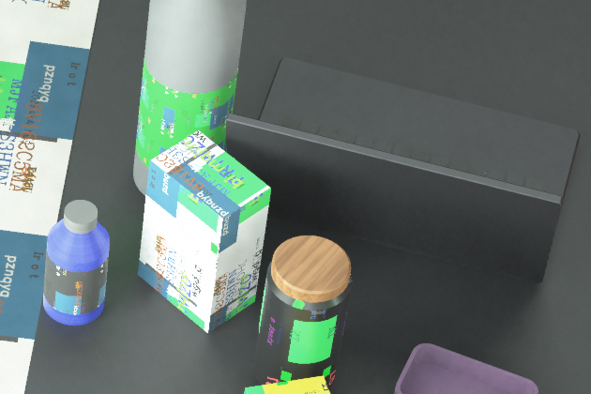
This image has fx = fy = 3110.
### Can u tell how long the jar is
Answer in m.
0.13 m

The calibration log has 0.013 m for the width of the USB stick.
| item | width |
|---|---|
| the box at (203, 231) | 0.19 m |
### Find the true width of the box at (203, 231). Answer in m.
0.19 m

